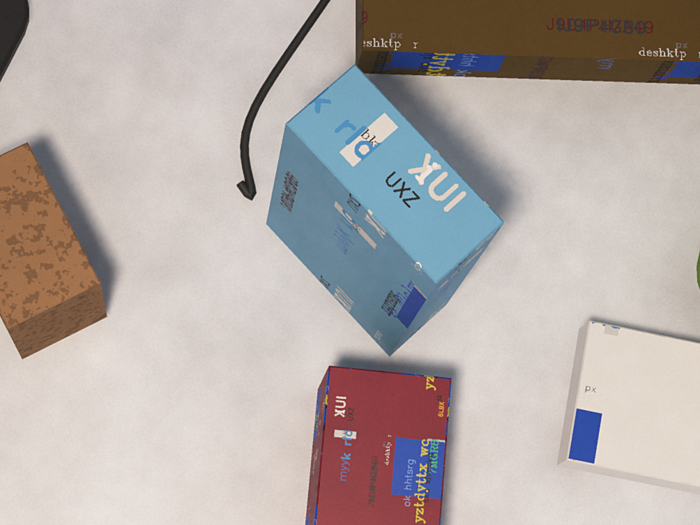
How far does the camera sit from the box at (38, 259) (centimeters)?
87.2 centimeters

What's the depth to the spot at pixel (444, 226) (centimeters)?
79.4 centimeters

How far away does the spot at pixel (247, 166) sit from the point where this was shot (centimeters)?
97.3 centimeters

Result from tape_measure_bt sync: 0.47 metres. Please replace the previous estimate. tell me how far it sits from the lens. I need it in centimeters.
47 centimeters

